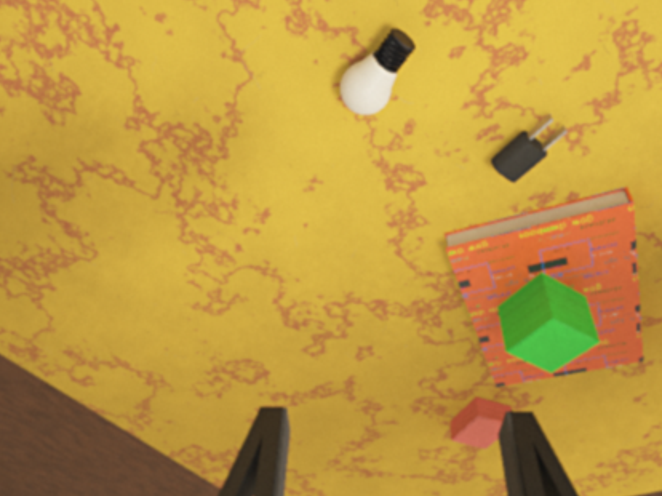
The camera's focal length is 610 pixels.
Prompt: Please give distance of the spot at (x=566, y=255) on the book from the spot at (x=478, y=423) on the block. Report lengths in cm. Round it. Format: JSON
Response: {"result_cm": 22}

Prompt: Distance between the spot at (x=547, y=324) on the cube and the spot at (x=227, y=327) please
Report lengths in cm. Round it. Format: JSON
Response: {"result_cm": 26}

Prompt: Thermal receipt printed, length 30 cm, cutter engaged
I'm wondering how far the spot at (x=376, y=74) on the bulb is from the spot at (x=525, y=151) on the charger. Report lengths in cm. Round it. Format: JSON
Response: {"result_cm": 11}

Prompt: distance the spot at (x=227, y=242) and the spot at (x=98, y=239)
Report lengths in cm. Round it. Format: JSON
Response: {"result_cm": 10}

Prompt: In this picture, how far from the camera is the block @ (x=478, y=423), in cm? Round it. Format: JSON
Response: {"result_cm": 57}

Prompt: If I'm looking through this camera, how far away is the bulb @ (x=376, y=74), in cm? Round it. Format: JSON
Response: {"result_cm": 34}

